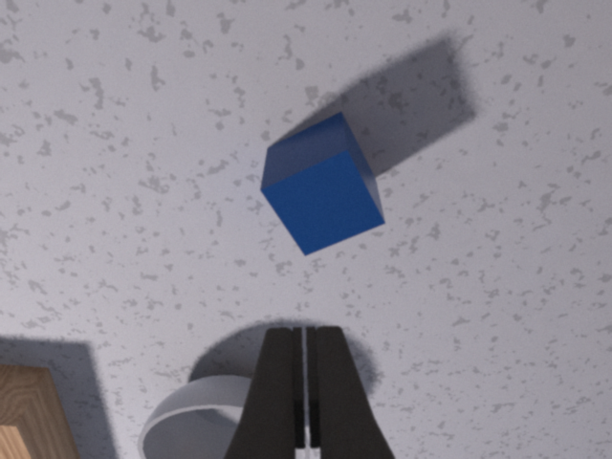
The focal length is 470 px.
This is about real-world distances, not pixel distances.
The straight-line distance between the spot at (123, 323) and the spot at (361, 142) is 167 mm.
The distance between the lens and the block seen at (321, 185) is 167 mm.
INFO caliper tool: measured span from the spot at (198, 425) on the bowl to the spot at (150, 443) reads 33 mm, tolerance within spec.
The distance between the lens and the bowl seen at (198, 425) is 284 mm.
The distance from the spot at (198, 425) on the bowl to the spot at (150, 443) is 33 mm.
